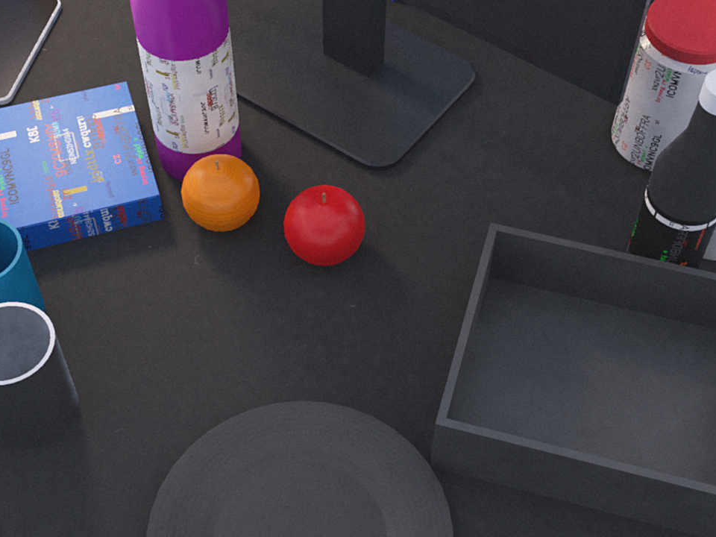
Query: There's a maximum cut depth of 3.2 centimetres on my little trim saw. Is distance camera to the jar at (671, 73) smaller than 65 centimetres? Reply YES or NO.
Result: NO
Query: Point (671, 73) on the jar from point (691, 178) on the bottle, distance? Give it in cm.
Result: It comes to 15 centimetres.
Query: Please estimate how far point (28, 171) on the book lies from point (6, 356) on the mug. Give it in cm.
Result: 19 centimetres or so.
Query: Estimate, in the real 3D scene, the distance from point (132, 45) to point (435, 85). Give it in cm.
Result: It comes to 31 centimetres.
